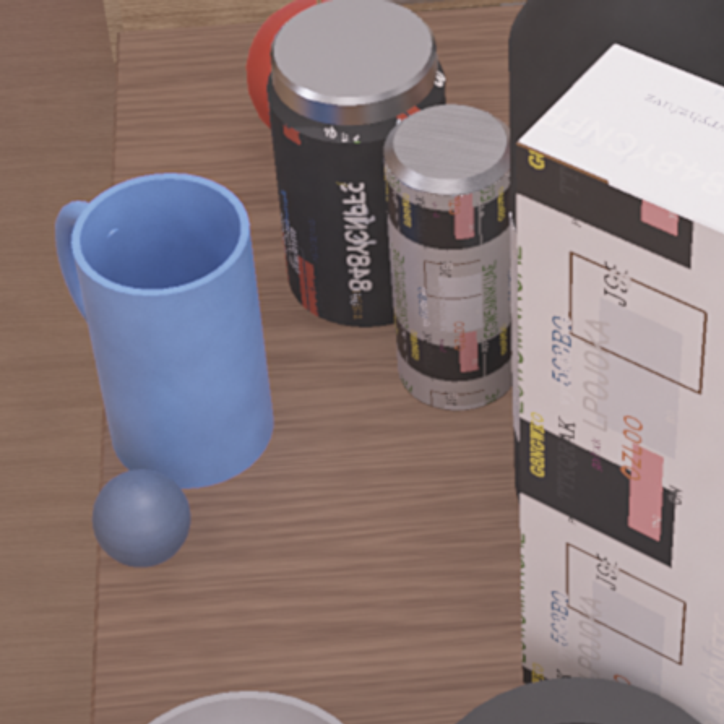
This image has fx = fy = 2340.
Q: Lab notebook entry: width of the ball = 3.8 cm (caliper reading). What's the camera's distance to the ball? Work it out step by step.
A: Actual size ≈ 3.8 cm, as given
Edges: (106, 553), (175, 484)
Size in the image = √((175 − 106)² + (553 − 484)²) = 98 px
Depth = focal length × actual size / size in the image = 2340 × 3.8 / 98 = 90.7 cm
